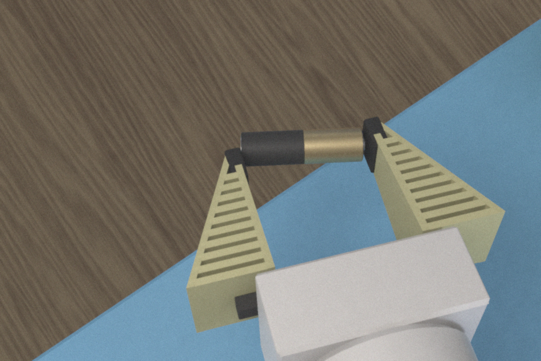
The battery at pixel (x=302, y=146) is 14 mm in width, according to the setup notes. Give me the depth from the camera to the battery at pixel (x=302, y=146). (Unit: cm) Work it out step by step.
Actual size = 1.4 cm (given)
Edges: (302, 130), (303, 164)
Size in pixels = sqrt((303 - 302)^2 + (164 - 130)^2) = 34 px
Focal length: about 810 px
Distance from the camera = focal length * actual size / size in pixels = 810 * 1.4 / 34 = 33.4 cm
